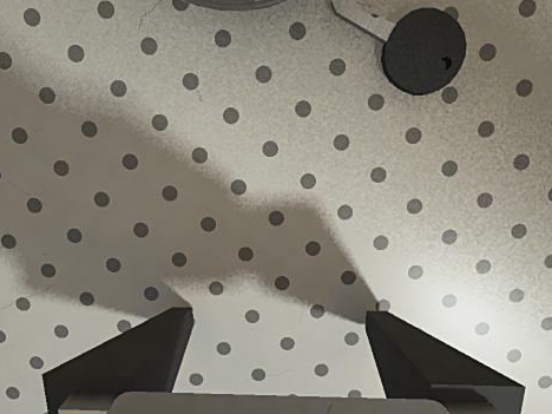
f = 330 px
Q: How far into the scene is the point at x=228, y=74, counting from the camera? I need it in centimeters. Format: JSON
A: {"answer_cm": 11.1}
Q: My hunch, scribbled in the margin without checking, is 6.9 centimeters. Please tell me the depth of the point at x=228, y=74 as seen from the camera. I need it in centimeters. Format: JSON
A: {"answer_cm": 11.1}
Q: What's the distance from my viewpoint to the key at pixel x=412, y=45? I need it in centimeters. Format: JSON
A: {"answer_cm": 10.6}
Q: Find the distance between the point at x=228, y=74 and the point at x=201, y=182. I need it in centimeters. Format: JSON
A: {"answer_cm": 3.7}
